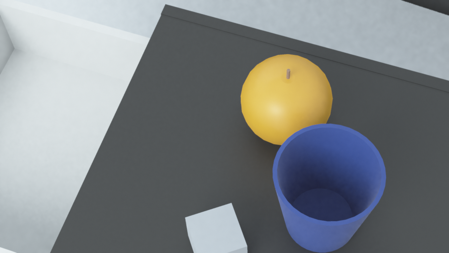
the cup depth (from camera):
64 centimeters
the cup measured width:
7.4 centimeters
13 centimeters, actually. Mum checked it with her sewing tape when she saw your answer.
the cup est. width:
13 centimeters
